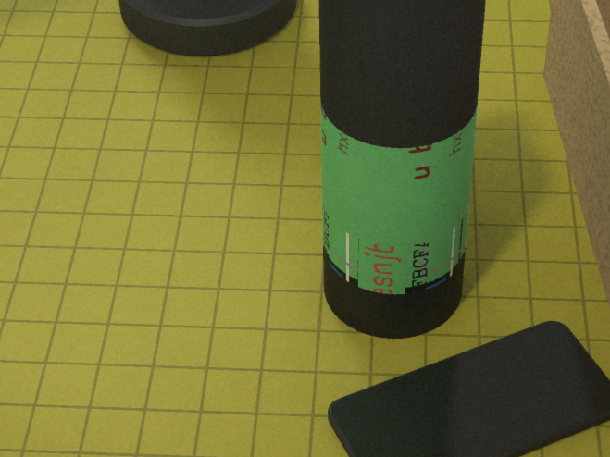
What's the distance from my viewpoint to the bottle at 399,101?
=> The camera is 732 millimeters from the bottle at 399,101.
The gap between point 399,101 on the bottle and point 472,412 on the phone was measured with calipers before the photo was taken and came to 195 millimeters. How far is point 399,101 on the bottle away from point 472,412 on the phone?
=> I get 195 millimeters.
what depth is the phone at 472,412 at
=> Depth: 809 millimeters.
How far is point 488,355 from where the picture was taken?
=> 839 millimeters from the camera.
